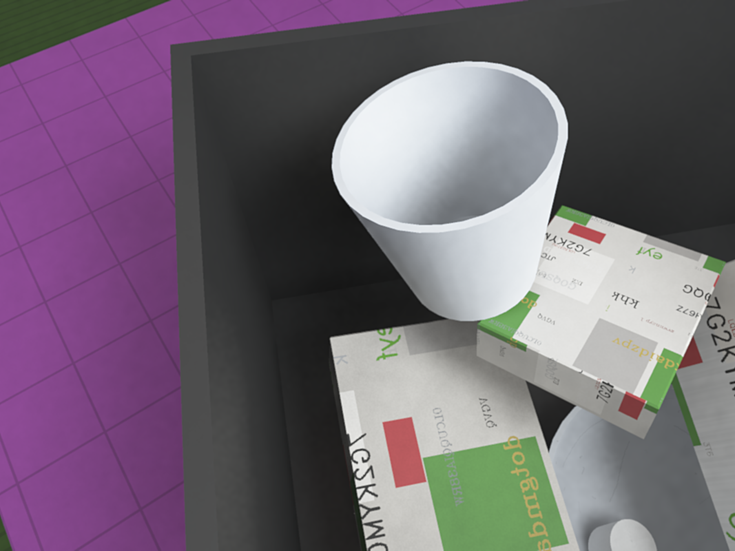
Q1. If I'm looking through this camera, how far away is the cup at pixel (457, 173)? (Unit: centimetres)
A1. 27

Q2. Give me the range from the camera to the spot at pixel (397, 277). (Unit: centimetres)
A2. 43.5

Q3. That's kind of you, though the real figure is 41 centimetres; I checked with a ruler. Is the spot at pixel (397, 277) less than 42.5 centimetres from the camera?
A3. yes

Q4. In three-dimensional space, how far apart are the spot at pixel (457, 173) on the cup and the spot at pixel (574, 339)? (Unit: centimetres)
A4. 8.4

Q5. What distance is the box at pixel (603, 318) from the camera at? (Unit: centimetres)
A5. 23.8

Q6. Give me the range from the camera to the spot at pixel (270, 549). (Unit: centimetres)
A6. 22.2

